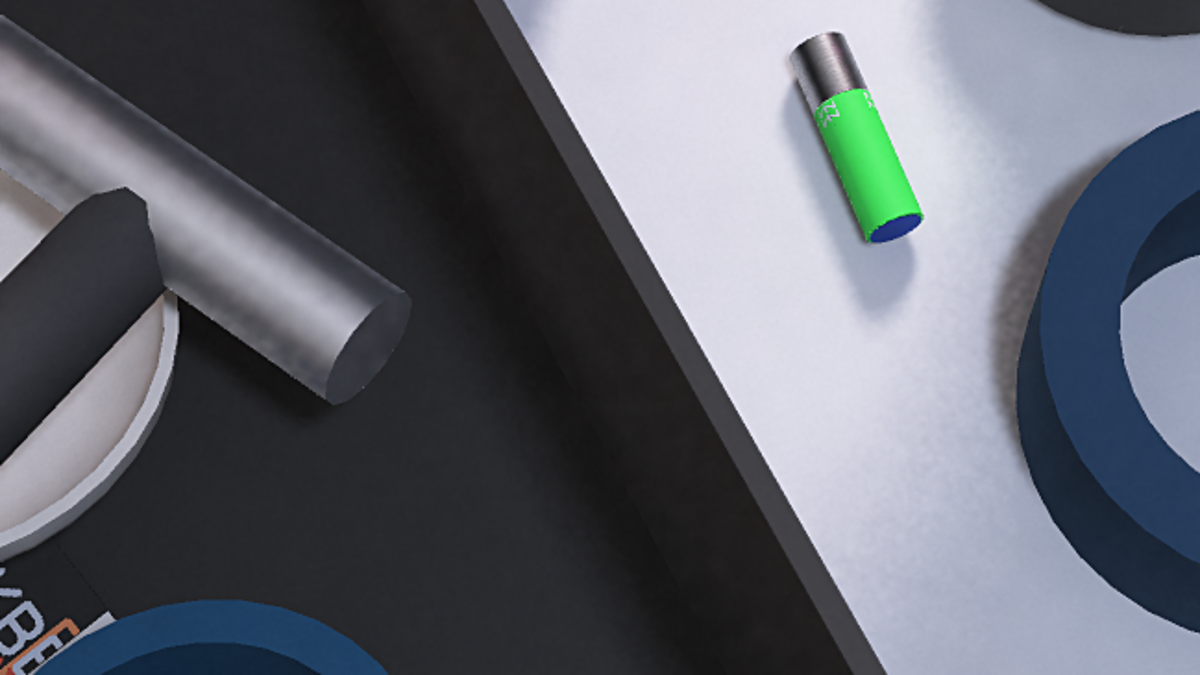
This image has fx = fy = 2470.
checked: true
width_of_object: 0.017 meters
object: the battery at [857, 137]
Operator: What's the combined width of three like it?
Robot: 0.051 meters
